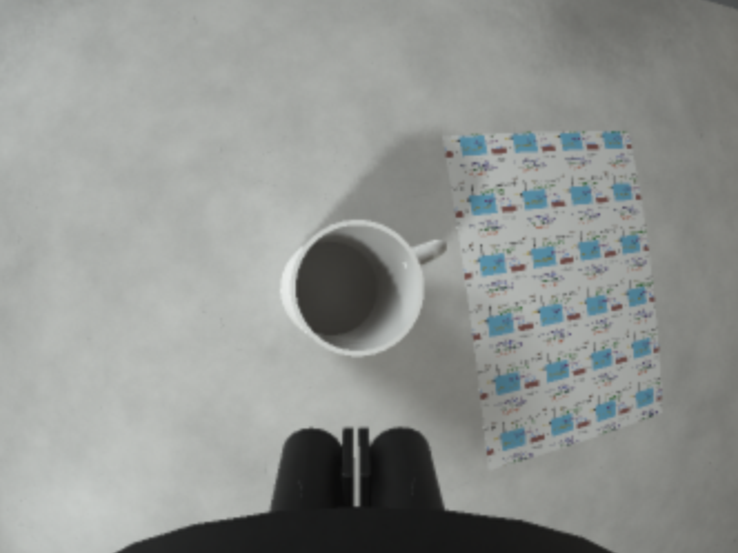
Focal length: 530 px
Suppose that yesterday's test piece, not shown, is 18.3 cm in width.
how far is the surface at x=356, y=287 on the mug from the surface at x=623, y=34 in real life 40.4 cm
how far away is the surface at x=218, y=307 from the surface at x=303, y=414 10.8 cm
